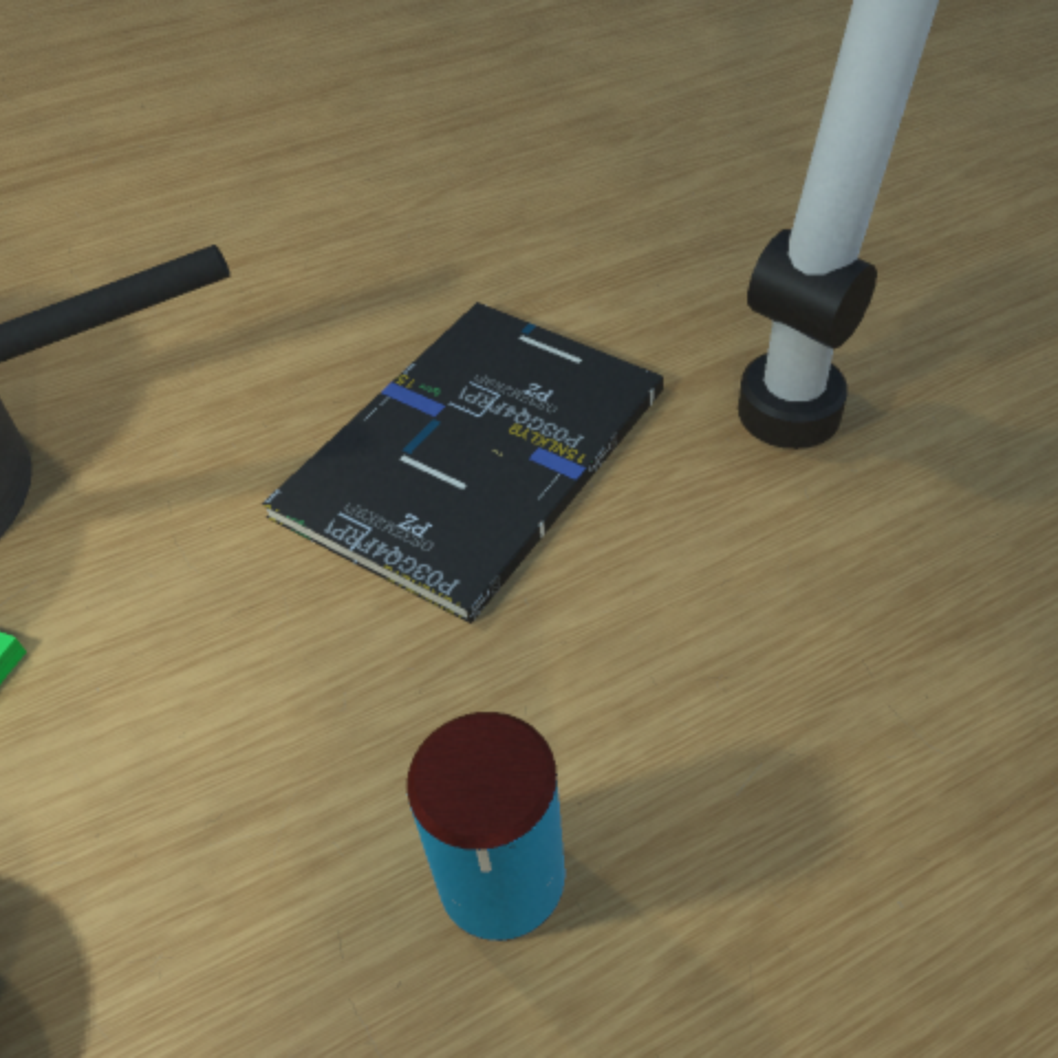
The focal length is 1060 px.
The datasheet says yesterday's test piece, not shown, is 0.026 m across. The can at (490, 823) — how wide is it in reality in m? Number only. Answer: 0.061
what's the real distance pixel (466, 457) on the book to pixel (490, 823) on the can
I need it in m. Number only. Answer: 0.337
